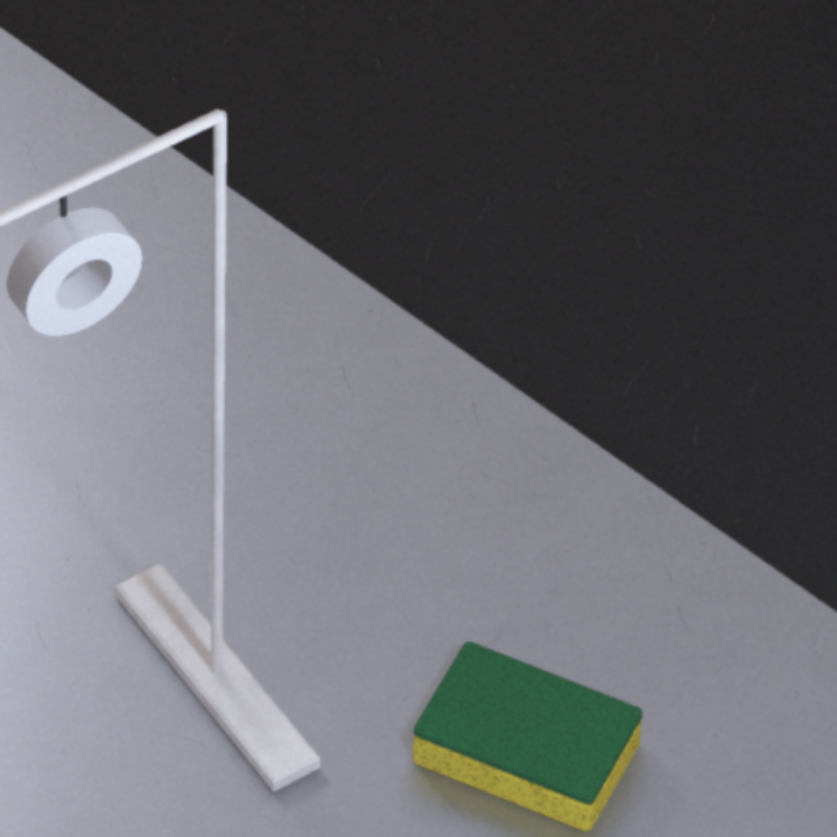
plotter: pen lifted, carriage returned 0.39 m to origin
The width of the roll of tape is 0.06 m.
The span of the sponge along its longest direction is 0.11 m.
